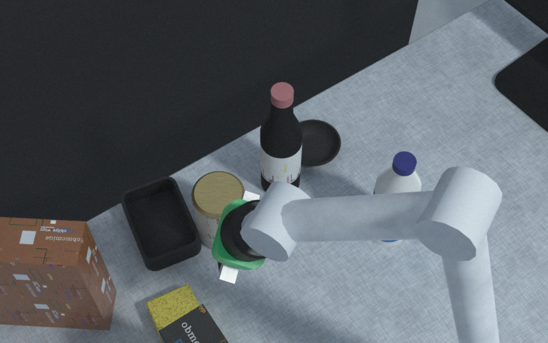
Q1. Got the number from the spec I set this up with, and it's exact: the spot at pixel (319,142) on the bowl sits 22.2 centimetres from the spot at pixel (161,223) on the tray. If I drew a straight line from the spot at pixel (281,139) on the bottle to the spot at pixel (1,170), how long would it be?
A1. 56.6 centimetres.

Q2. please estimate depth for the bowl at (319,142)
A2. 97.7 centimetres.

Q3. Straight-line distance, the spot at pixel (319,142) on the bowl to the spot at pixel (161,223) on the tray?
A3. 22.2 centimetres.

